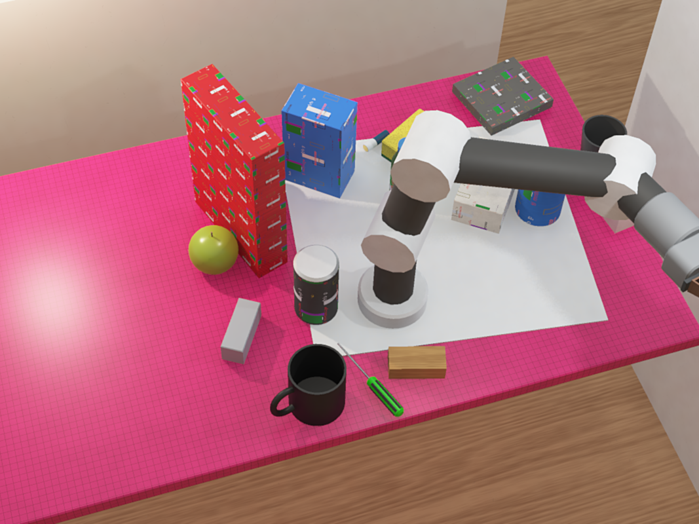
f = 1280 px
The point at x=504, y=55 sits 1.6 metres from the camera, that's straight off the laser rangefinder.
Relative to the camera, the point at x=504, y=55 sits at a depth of 1.6 metres.
